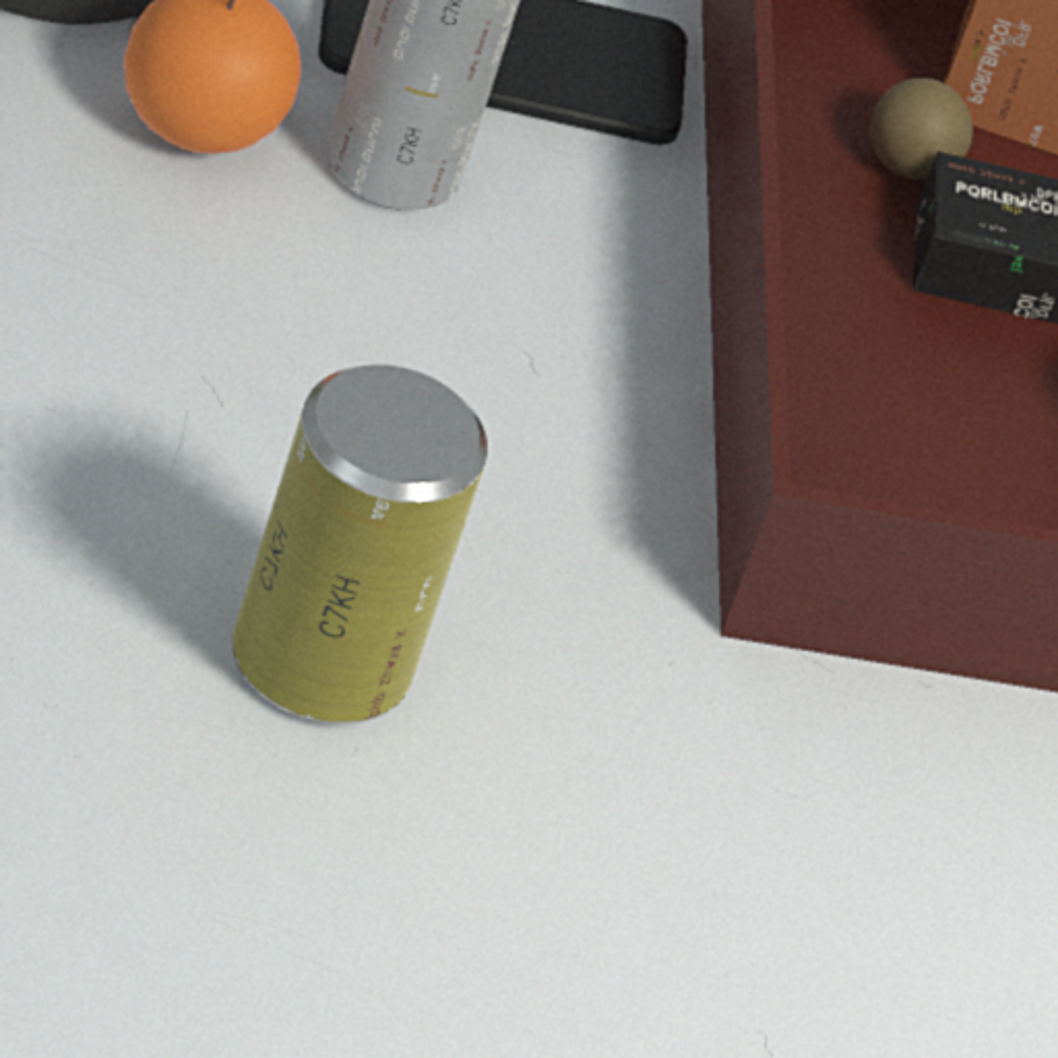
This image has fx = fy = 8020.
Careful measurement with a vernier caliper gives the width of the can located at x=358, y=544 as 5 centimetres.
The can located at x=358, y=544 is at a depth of 214 centimetres.
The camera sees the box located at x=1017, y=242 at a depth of 238 centimetres.
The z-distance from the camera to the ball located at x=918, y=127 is 240 centimetres.
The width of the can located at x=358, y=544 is 5 centimetres.
